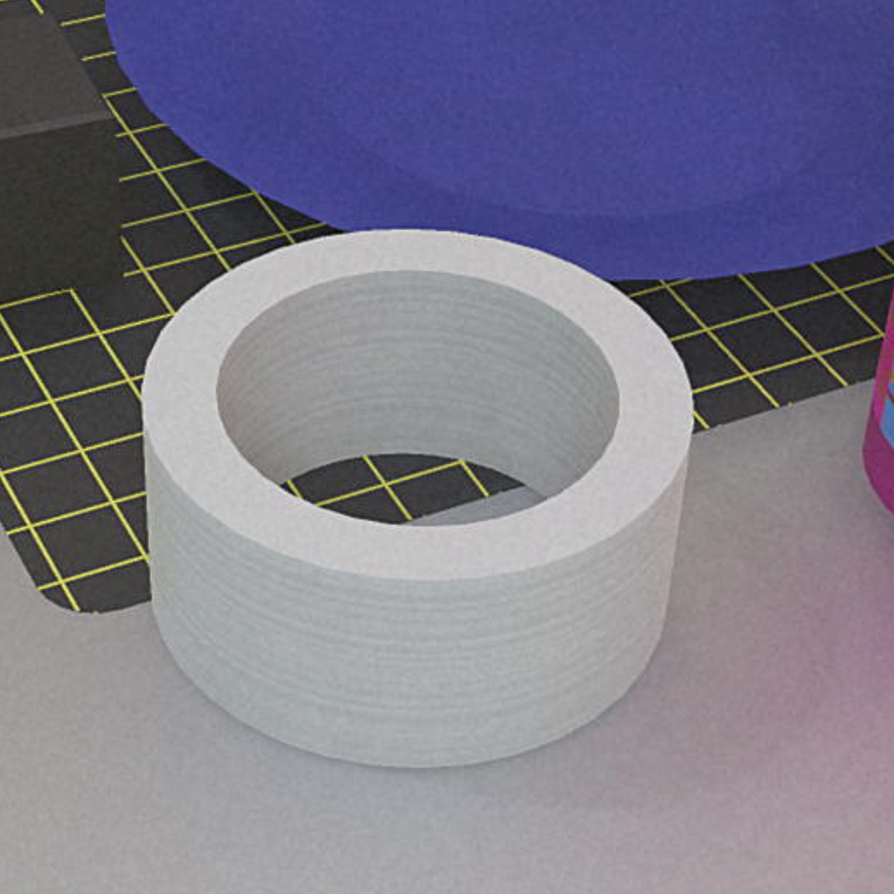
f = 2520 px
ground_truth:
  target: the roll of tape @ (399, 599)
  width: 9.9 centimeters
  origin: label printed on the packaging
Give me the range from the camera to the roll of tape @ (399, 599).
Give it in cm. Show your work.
Real size = 9.9 cm (given)
Edges: (147, 498), (682, 498)
Size in the image = 682 - 147 = 535 px
Distance = focal length · real size / size in the image = 2520 · 9.9 / 535 = 46.6 cm
